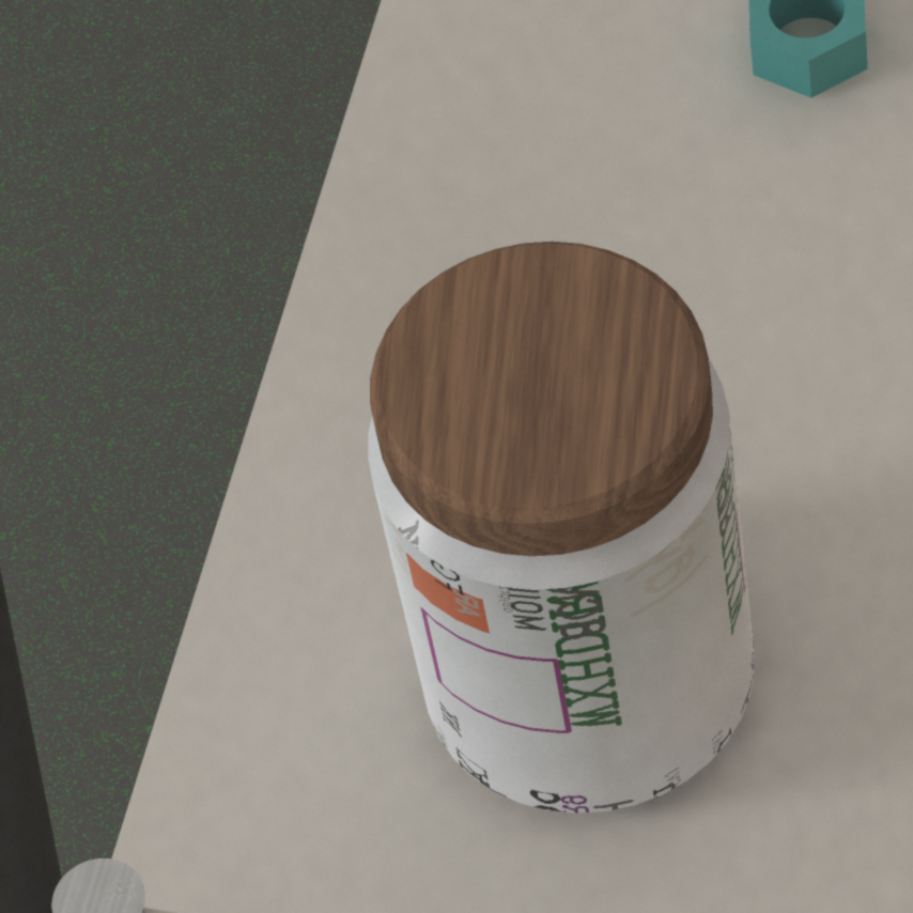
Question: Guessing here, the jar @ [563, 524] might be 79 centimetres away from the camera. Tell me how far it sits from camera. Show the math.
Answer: Actual size ≈ 6.5 cm
Edges: (393, 561), (736, 492)
Size in the image = sqrt((736 - 393)^2 + (561 - 492)^2) = 350 px
Focal length ≈ 4090 px
Distance = focal length * actual size / size in the image = 4090 * 6.5 / 350 = 76.0 cm
